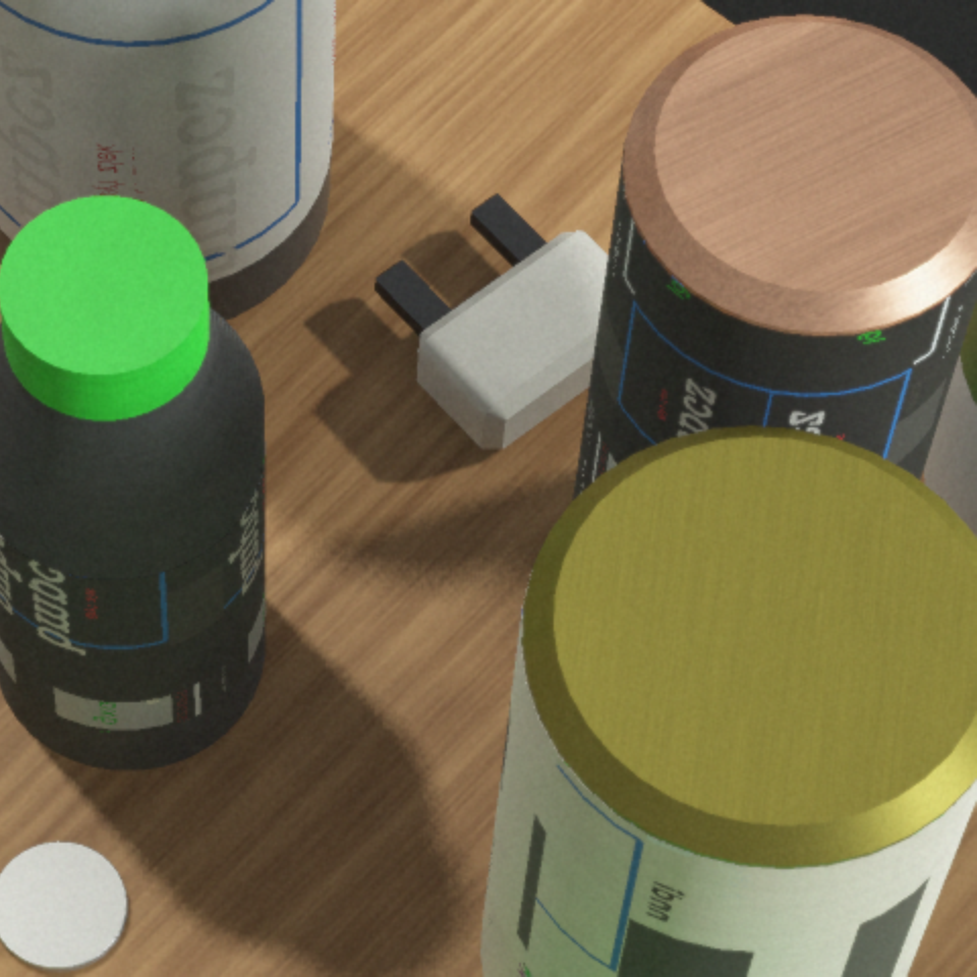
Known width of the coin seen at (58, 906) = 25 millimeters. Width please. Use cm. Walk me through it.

Real size ≈ 2.5 cm, as given
There's nothing to calculate: the width is 2.5 cm.
